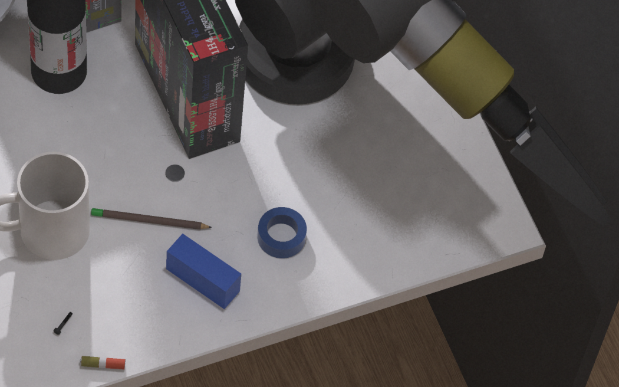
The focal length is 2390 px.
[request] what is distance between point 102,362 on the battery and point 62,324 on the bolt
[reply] 6 cm
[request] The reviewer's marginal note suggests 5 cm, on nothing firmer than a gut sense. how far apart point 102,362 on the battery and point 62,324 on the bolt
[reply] 6 cm
